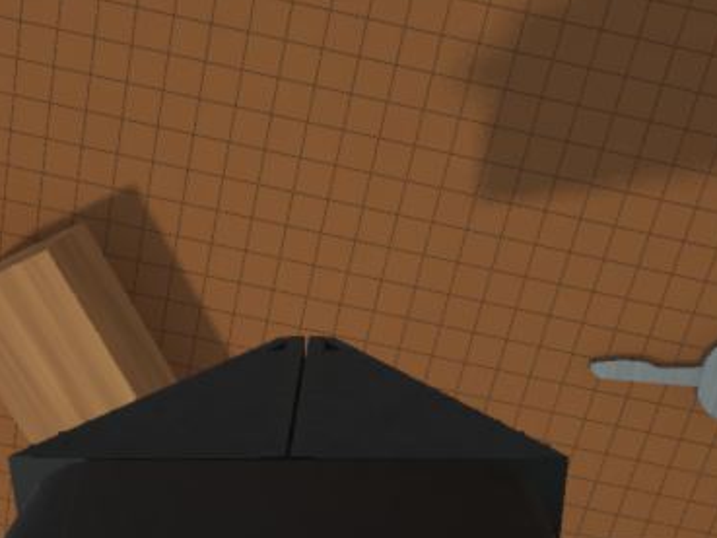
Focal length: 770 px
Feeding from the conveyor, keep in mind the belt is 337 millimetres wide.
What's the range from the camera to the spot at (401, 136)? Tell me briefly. Somewhere near 197 millimetres.
